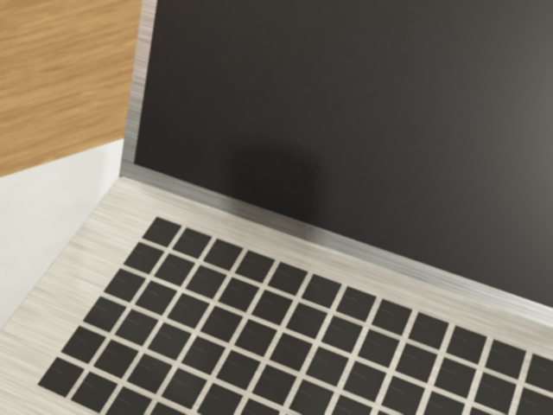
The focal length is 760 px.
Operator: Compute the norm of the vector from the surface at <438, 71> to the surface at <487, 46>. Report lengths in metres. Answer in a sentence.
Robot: I get 0.025 metres.
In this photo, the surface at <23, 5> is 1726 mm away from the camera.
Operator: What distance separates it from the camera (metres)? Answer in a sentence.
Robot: That's 1.726 metres.
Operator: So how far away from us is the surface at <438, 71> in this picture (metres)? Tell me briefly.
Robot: 0.358 metres from the camera.
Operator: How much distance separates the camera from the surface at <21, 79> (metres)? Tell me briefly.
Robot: Depth: 1.565 metres.
